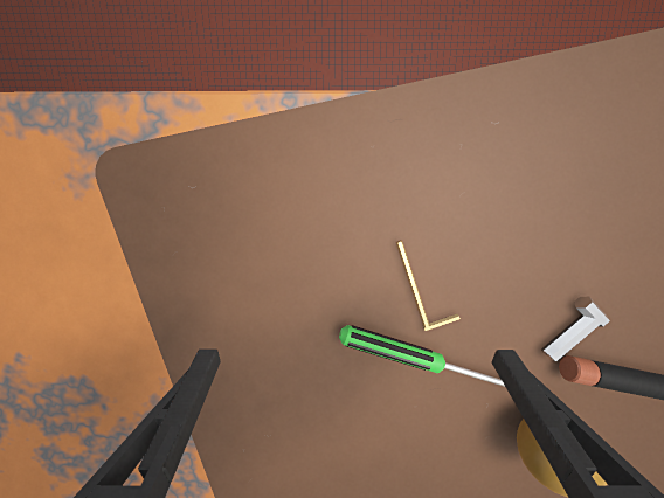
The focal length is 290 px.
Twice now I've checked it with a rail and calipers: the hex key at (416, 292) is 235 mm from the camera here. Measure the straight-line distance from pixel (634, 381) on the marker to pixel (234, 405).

334 mm

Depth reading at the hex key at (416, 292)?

The stated value is 235 mm.

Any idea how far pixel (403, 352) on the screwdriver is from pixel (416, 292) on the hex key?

48 mm

